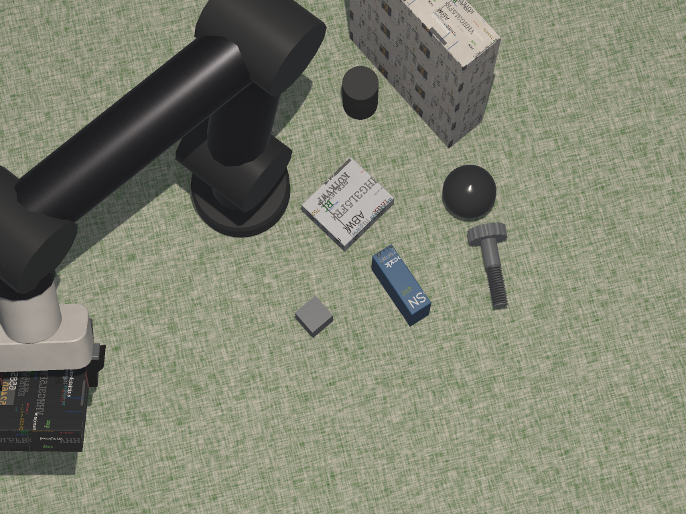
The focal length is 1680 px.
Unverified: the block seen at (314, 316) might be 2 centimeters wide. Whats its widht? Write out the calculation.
Distance from the camera ≈ 203.3 cm
Edge pixels: (303, 326), (325, 307)
Size in the image = sqrt((325 - 303)^2 + (326 - 307)^2) = 29 px
Actual size = distance from the camera * size in the image / focal length = 203.3 * 29 / 1680 = 3.5 cm
